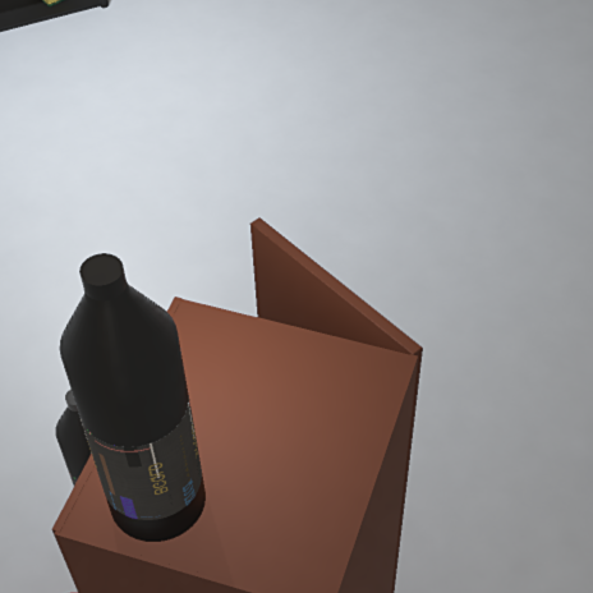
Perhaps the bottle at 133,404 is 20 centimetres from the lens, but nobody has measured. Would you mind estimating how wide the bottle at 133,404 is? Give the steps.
Distance from the camera ≈ 82.2 cm
Edges: (80, 412), (185, 381)
Span in pixels = √((185 − 80)² + (412 − 381)²) = 109 px
Focal length ≈ 1080 px
Actual span = distance from the camera × span in pixels / focal length = 82.2 × 109 / 1080 = 8.3 cm
